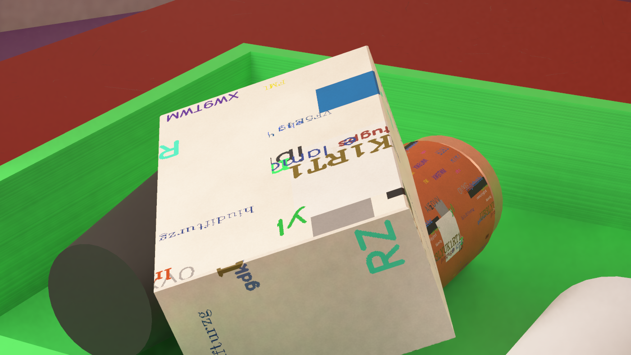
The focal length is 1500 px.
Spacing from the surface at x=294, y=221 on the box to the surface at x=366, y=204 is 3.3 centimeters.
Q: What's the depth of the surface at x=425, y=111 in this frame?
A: around 105.5 centimeters
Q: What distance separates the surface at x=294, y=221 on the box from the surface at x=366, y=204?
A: 3.3 centimeters
